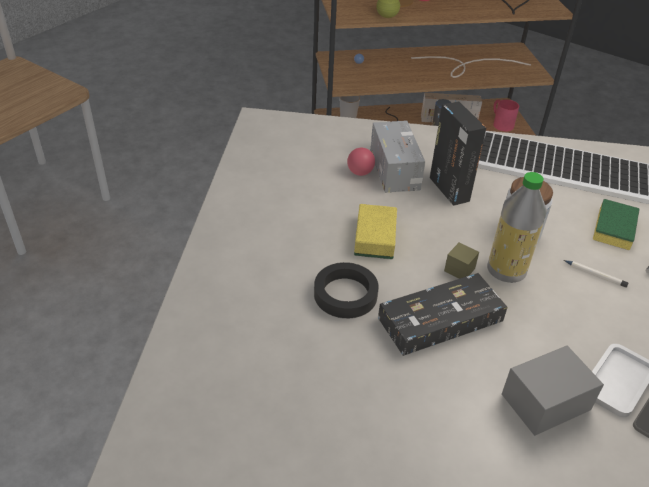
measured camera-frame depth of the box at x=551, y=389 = 0.96 meters
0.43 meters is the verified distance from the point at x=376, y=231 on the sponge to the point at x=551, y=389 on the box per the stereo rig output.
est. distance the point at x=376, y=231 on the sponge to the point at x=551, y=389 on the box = 0.43 meters
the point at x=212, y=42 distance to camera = 3.73 meters
